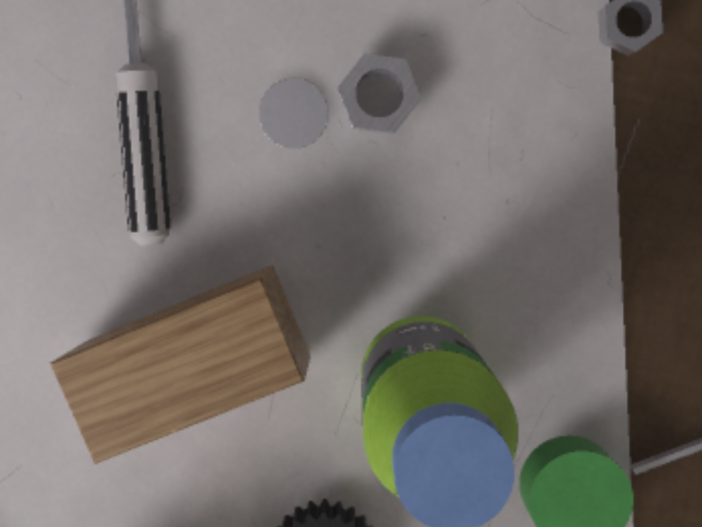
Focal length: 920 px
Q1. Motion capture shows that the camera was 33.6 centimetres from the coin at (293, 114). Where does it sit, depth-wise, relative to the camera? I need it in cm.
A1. 33.6 centimetres.

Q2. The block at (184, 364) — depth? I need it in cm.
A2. About 30.1 centimetres.

